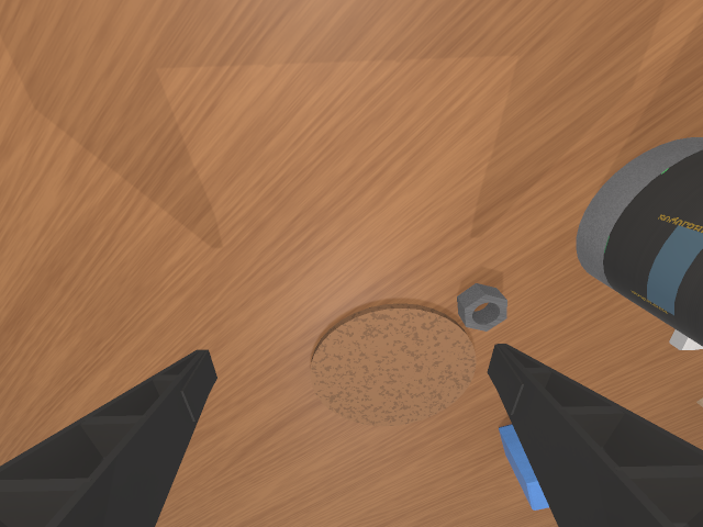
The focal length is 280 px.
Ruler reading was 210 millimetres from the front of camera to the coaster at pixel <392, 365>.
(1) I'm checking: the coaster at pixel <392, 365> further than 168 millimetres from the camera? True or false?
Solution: True.
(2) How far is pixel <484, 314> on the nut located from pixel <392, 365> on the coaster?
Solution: 75 millimetres.
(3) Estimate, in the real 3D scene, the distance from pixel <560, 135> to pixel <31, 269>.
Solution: 313 millimetres.
